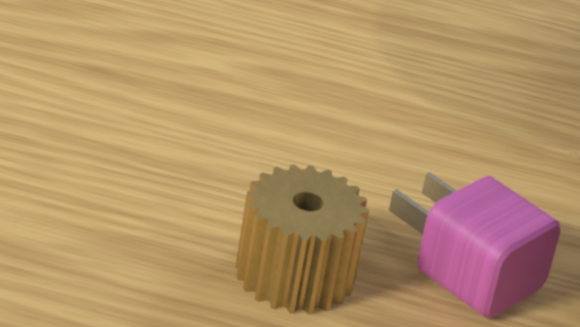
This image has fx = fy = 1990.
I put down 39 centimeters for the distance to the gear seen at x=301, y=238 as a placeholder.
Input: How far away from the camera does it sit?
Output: 47 centimeters
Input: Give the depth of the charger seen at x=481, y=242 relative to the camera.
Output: 48 centimeters
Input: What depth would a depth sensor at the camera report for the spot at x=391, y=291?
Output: 49 centimeters
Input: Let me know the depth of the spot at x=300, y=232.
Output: 47 centimeters
